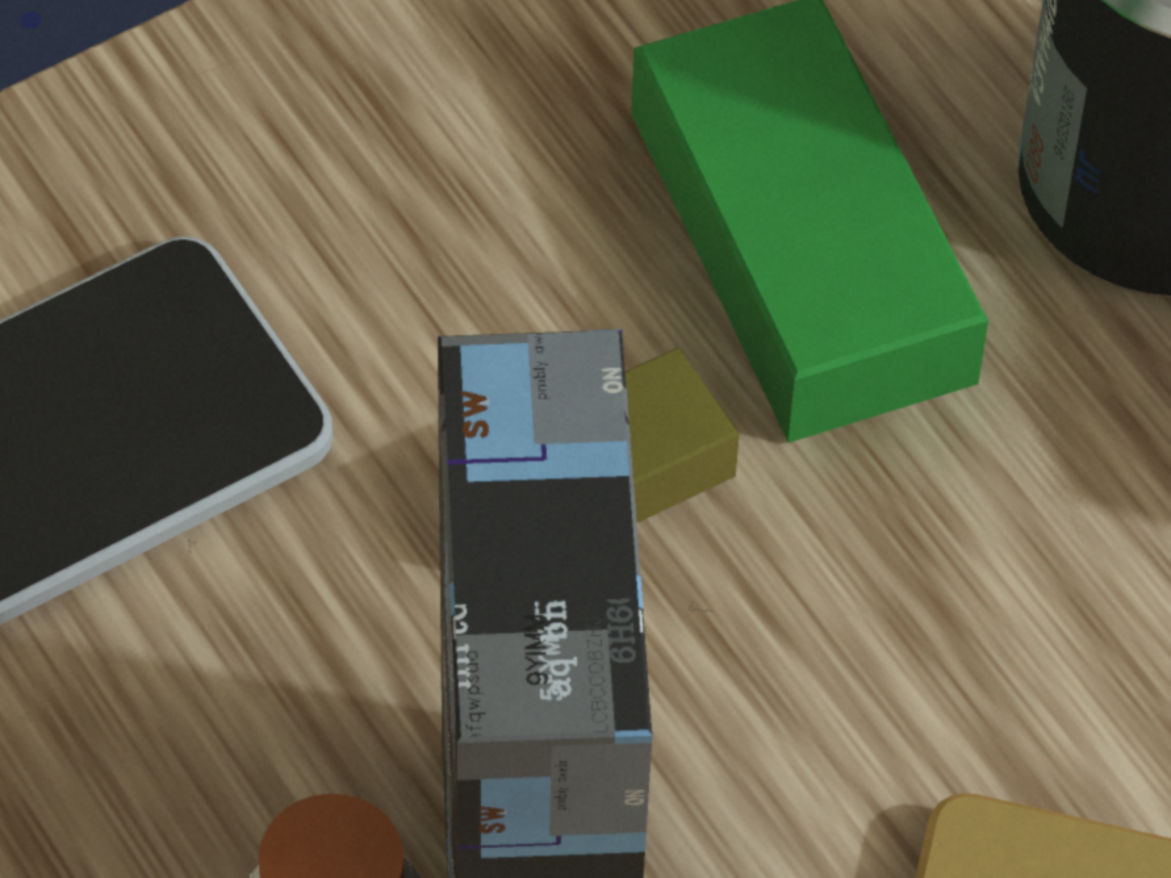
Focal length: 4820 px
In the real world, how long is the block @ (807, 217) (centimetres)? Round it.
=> 11 cm.
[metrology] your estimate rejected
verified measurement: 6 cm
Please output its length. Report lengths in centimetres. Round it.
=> 6 cm.
